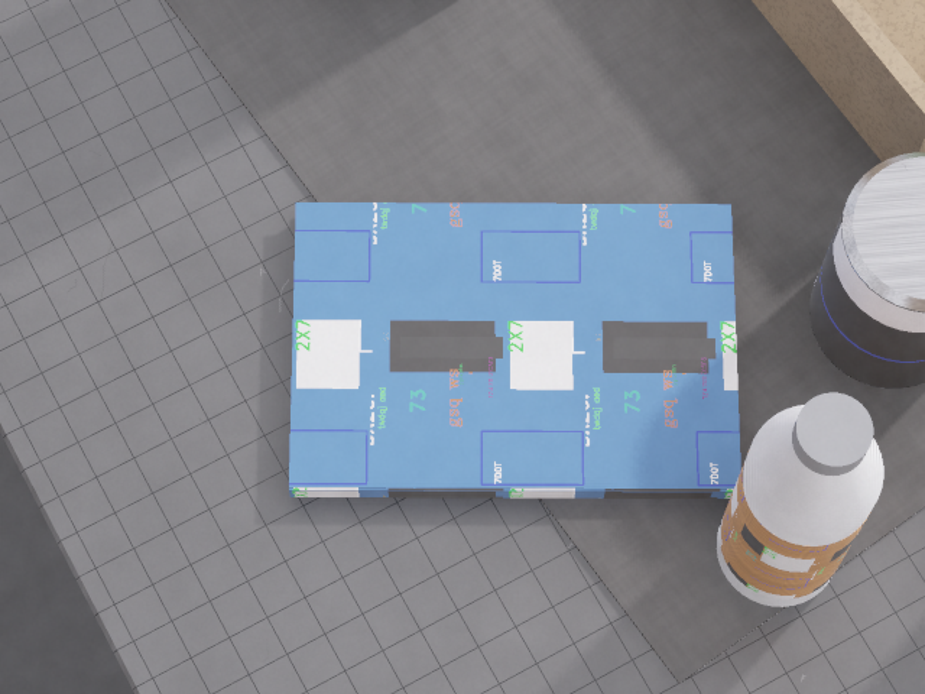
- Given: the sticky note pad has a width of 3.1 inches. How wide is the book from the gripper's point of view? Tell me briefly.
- Around 5.6 inches across.
